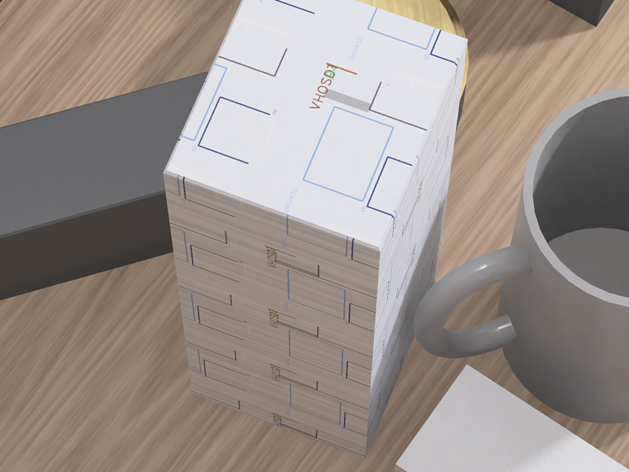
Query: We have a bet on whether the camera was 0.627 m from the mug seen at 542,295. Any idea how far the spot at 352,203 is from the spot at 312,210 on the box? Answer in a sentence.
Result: Measured in 3D, the distance from the spot at 312,210 on the box to the spot at 352,203 is 0.011 m.
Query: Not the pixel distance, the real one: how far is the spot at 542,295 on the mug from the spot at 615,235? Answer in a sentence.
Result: The segment joining the spot at 542,295 on the mug and the spot at 615,235 has a length of 0.104 m.
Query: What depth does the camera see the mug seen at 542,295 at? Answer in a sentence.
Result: The mug seen at 542,295 has a depth from the camera of 0.794 m.
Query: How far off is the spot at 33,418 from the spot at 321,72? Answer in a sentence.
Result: The 3D distance between the spot at 321,72 and the spot at 33,418 comes to 0.221 m.
